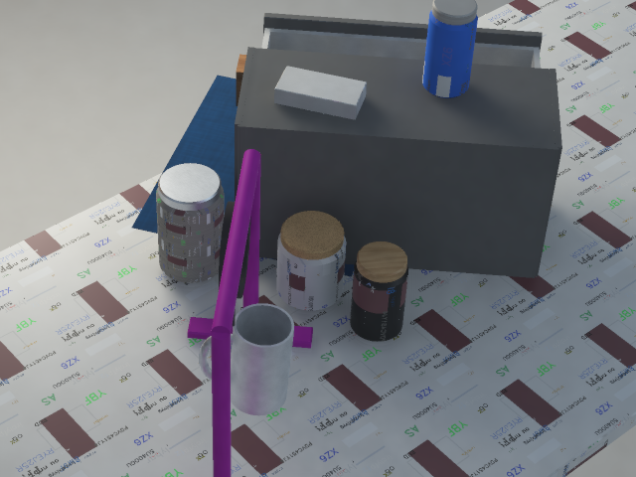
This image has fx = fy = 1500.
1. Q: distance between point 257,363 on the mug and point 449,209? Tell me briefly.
Just about 0.42 m.
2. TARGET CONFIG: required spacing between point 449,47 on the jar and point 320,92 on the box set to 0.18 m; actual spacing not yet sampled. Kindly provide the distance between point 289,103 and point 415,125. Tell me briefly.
Looks like 0.16 m.
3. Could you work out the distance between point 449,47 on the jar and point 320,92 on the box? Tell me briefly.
It's about 0.17 m.
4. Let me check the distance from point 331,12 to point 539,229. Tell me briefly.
My estimate is 2.08 m.
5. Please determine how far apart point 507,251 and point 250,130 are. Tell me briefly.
Looks like 0.39 m.
